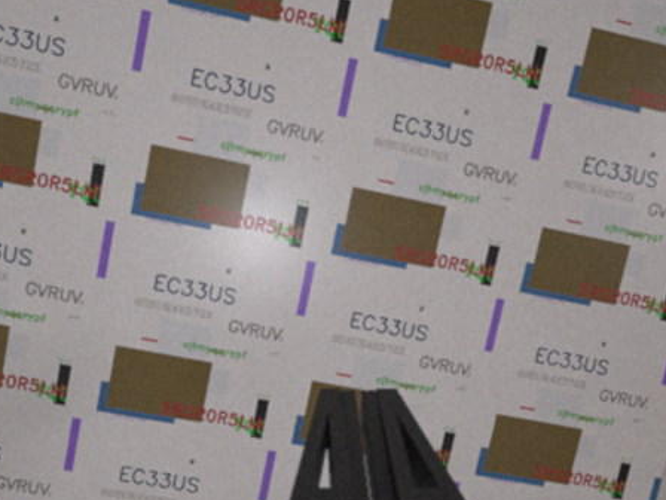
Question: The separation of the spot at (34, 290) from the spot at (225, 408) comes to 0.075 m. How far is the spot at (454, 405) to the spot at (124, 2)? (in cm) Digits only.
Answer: 17.5

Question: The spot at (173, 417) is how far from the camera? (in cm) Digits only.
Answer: 19.8

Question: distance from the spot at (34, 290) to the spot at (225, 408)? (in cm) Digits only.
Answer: 7.5

